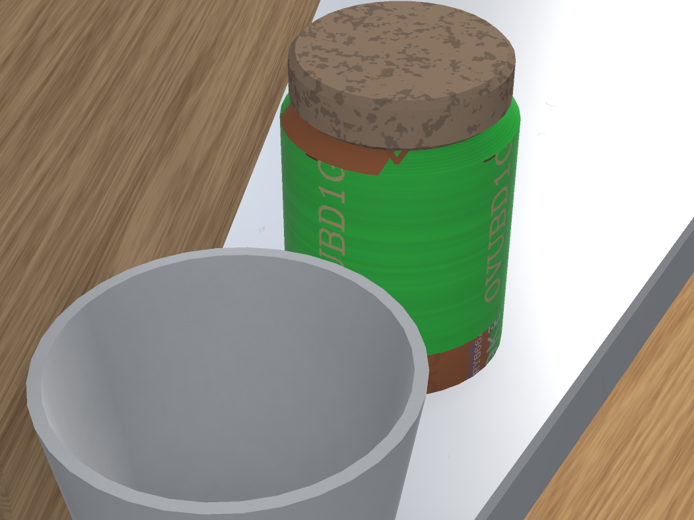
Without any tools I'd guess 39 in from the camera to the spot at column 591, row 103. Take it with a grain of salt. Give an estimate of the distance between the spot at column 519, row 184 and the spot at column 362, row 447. 7.8 in
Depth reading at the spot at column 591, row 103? 21.1 in
